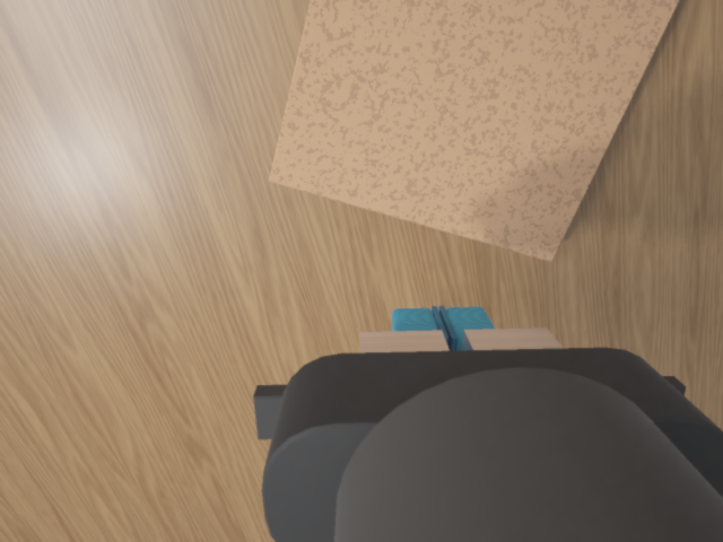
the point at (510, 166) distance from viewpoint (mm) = 212
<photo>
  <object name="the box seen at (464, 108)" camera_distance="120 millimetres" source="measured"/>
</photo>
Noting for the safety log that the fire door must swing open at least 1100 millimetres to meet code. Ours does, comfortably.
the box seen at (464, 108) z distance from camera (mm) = 120
